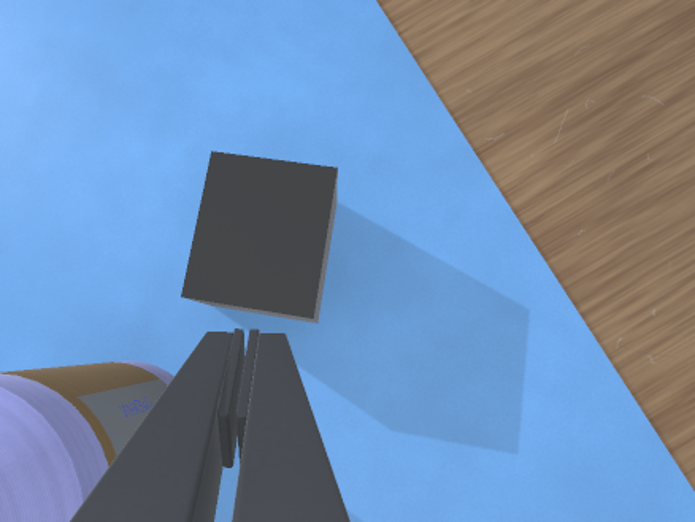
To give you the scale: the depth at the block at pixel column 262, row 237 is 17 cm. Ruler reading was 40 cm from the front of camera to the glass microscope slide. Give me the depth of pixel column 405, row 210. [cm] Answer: 21.8 cm
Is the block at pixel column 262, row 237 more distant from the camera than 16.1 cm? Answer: yep
